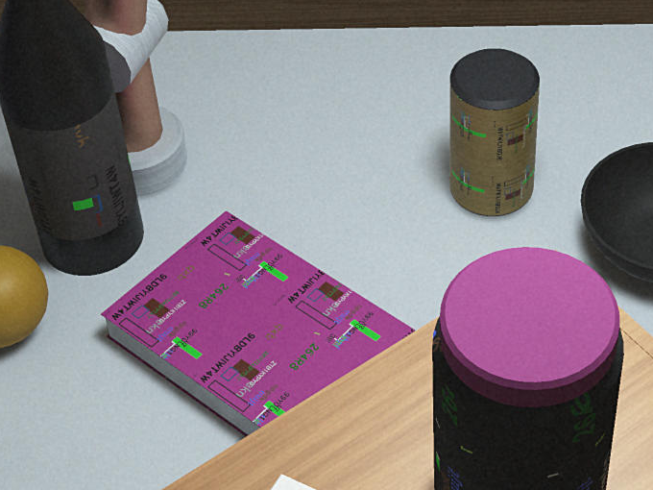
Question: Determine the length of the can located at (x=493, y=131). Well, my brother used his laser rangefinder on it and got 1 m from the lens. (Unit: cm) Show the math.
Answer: Distance = 100.0 cm (your figure)
Opposite edges: (494, 48), (494, 215)
Size in pixels = 215 - 48 = 167 px
Focal length: about 1470 px
Actual size = distance * size in pixels / focal length = 100.0 * 167 / 1470 = 11.4 cm
